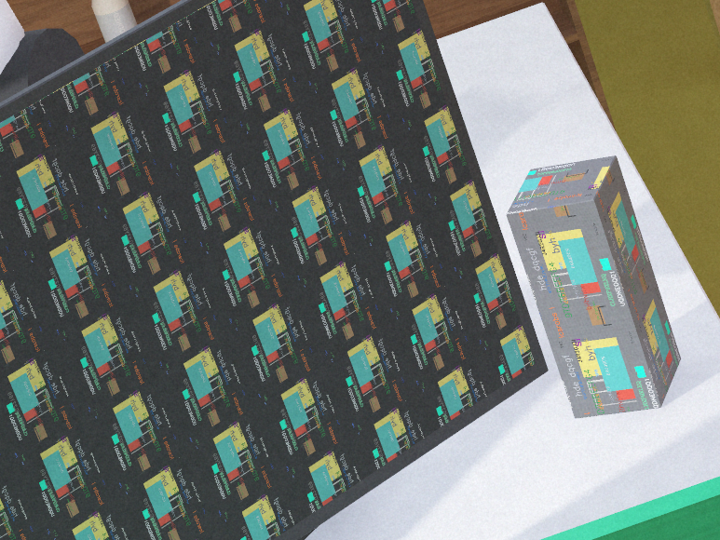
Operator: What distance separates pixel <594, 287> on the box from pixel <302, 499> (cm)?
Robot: 32 cm
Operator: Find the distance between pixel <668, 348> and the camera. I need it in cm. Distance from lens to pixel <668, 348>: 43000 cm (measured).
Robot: That 43000 cm doesn't fit this picture. I'd estimate 250 cm.
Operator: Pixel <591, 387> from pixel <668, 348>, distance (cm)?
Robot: 7 cm
